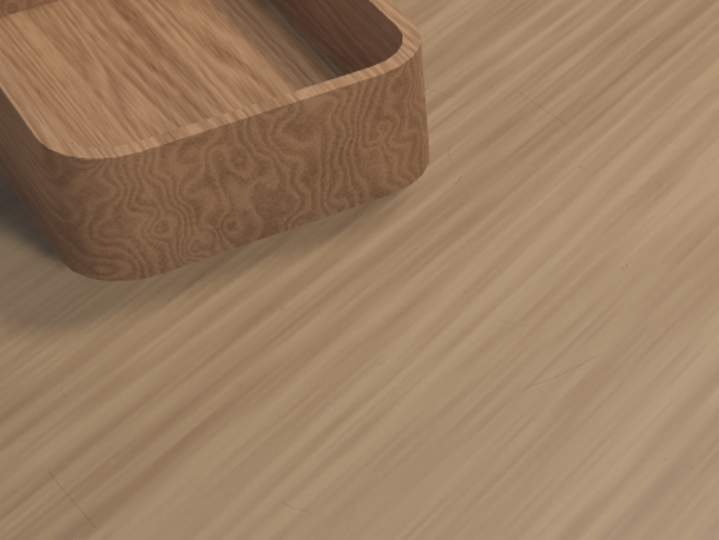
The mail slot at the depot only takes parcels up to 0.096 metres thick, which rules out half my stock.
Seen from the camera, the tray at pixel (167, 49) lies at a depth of 0.705 metres.
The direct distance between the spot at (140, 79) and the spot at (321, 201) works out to 0.1 metres.
